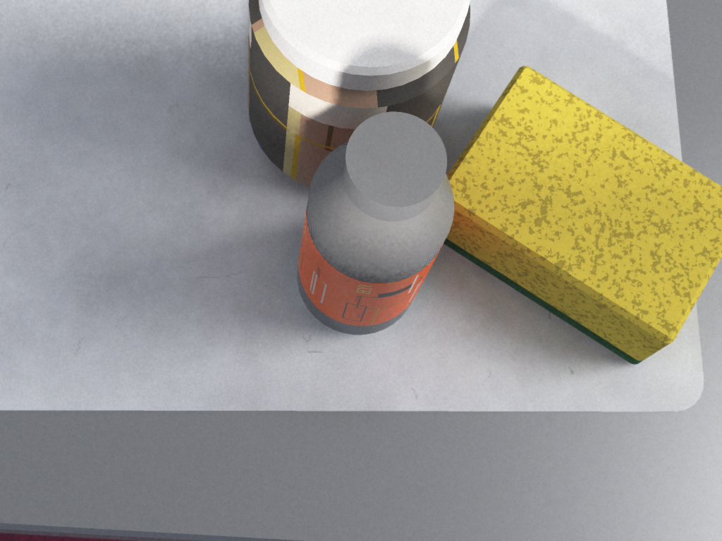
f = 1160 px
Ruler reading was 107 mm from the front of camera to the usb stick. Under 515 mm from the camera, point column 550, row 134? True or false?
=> True
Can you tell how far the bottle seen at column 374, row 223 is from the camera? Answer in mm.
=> 351 mm
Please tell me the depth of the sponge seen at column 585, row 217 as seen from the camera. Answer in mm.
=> 429 mm
